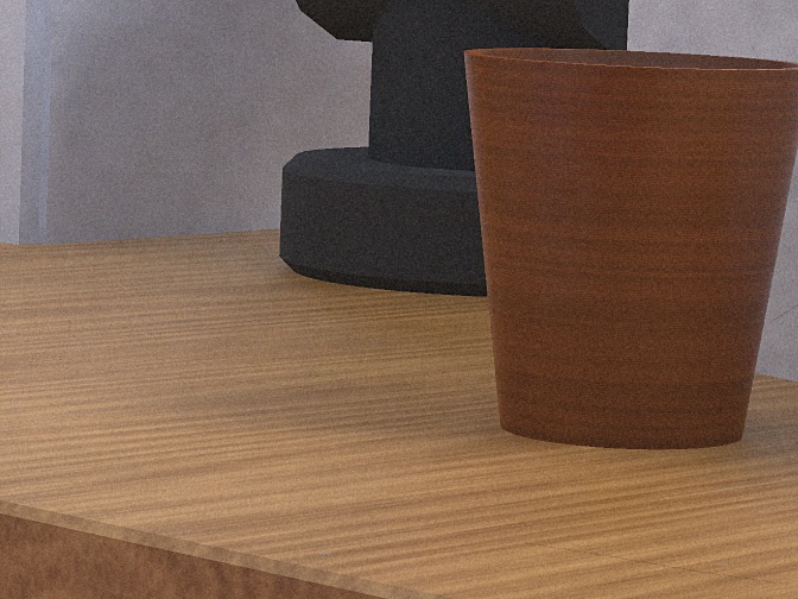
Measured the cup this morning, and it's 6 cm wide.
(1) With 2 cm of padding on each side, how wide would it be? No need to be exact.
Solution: 10 cm.
